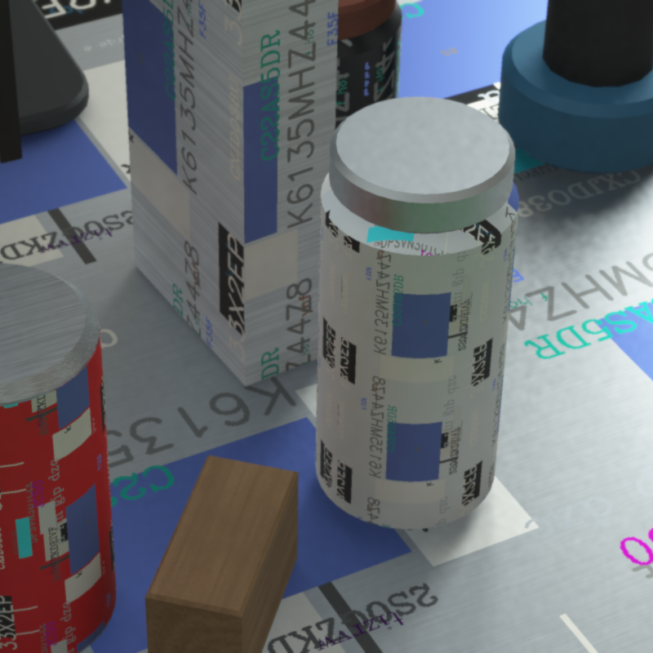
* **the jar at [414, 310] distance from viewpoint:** 26.7 inches
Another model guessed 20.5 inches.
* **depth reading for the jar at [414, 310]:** 26.7 inches
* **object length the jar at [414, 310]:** 5.9 inches
